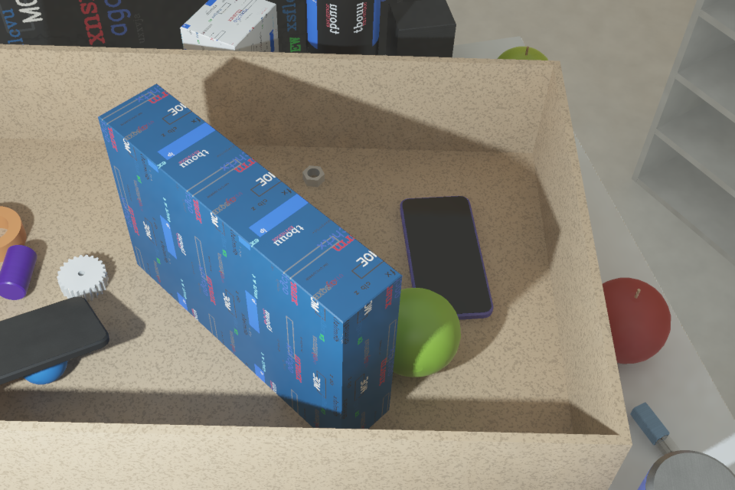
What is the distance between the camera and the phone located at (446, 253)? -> Maybe 0.86 m.
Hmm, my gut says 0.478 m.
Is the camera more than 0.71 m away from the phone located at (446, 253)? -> yes
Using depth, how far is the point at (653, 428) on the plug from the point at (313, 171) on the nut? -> Around 0.405 m, point to point.
